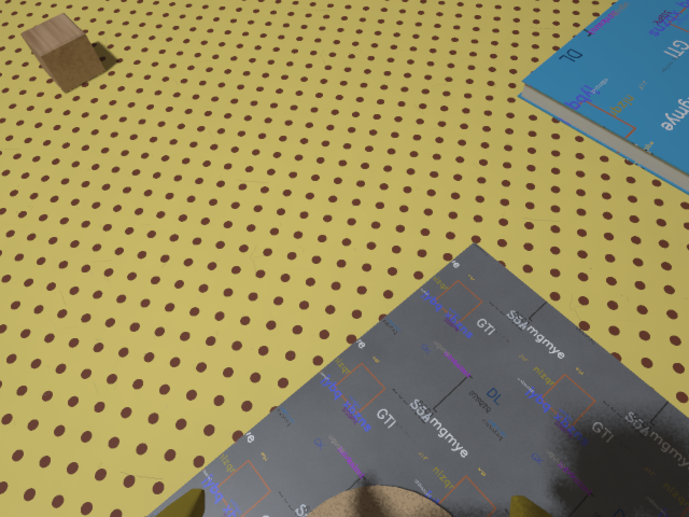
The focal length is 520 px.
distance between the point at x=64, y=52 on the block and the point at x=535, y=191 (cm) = 34
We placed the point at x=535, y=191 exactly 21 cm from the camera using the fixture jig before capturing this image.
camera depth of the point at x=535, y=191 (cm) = 21
